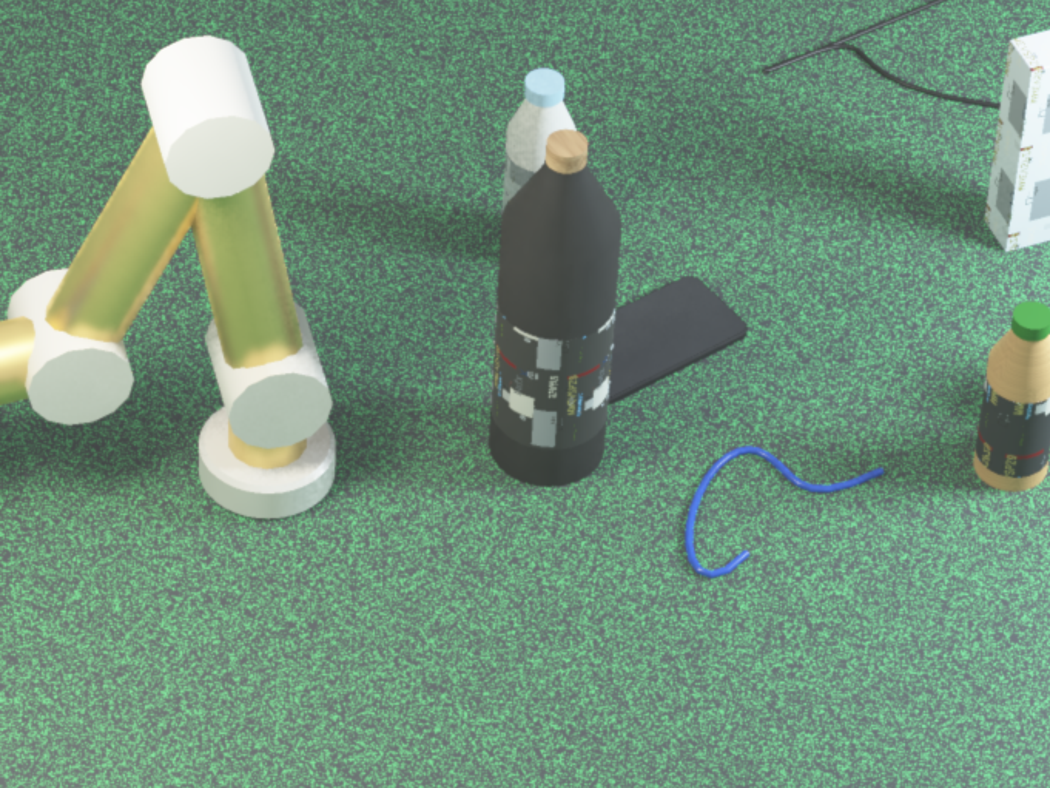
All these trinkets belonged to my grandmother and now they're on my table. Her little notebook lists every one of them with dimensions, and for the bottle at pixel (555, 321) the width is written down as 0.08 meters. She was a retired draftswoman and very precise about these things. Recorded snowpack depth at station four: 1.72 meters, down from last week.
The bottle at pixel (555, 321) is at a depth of 3.93 meters.
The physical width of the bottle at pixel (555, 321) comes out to 0.08 meters.
